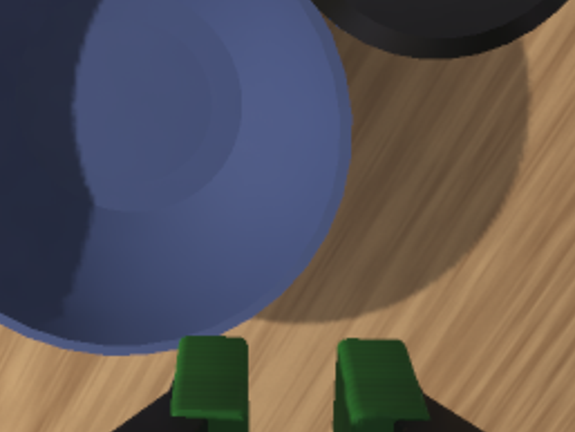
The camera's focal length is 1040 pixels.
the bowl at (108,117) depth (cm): 29.7
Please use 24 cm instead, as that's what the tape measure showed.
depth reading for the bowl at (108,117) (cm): 24
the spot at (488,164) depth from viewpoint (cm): 24.9
